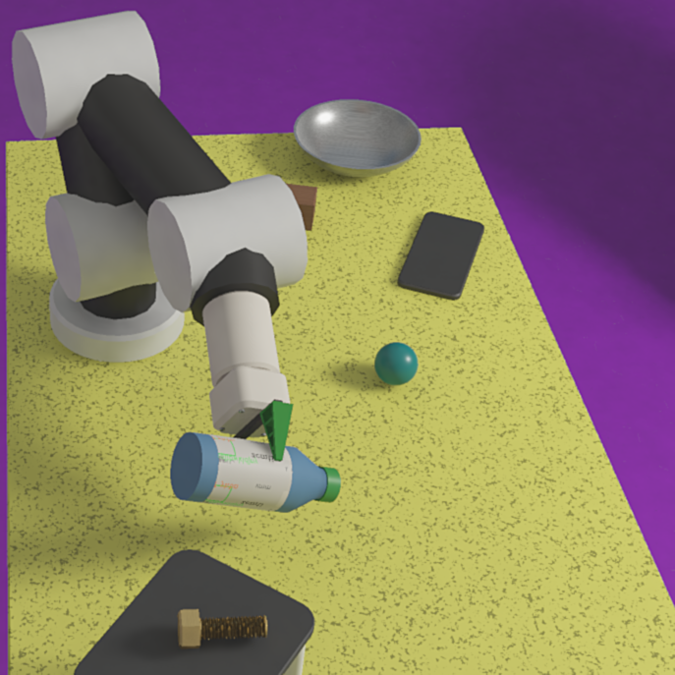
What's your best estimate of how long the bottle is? Roughly 15 centimeters at its longest.
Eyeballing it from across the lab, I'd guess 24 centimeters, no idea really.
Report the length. Roughly 15 centimeters.
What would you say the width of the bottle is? It's about 5 centimeters across.
